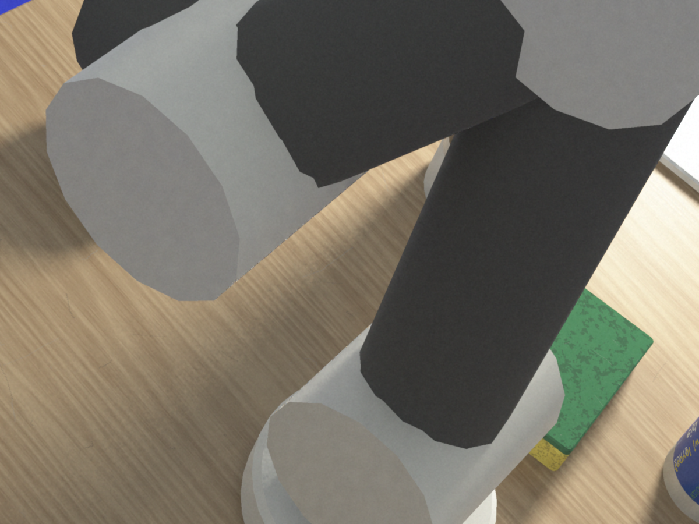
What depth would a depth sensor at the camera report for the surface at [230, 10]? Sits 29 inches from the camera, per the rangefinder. 29 inches
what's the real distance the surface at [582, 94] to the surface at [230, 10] 6.1 inches
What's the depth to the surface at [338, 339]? 42.4 inches
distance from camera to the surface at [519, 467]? 41.8 inches
